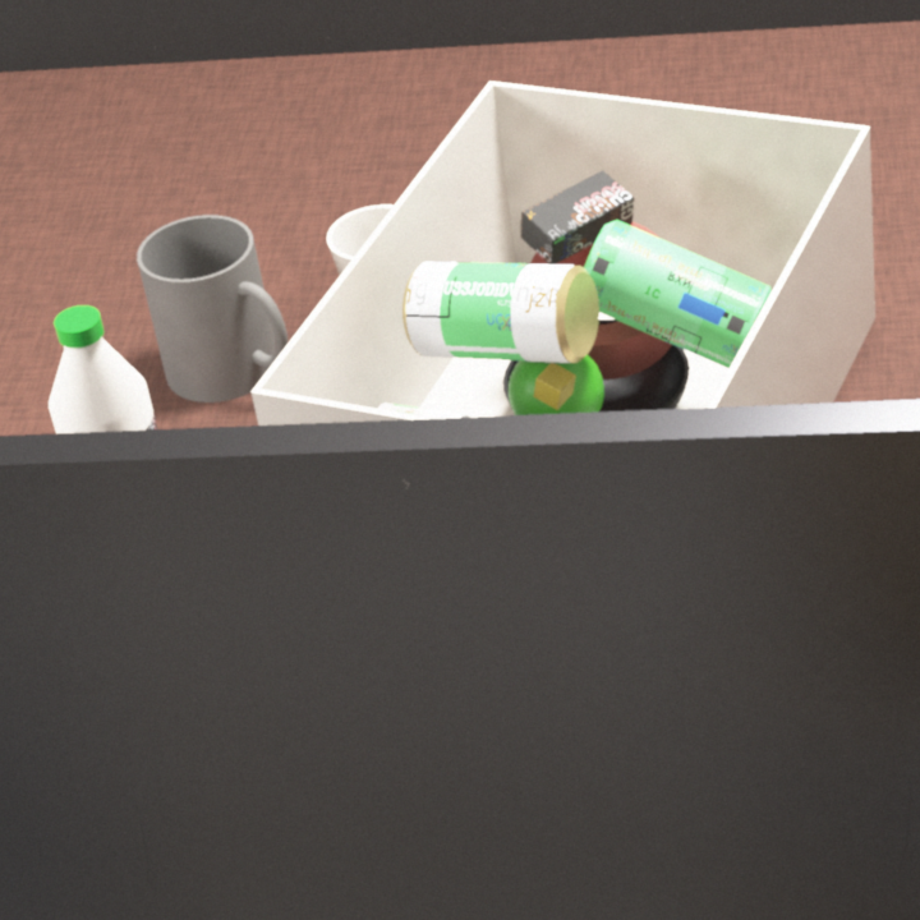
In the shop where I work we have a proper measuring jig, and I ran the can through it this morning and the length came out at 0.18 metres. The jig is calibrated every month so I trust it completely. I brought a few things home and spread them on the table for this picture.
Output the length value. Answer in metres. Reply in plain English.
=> Along its longest axis, the can measures 0.18 metres.
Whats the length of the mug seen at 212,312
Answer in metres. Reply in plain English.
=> The overall length of the mug seen at 212,312 works out to 0.19 metres.
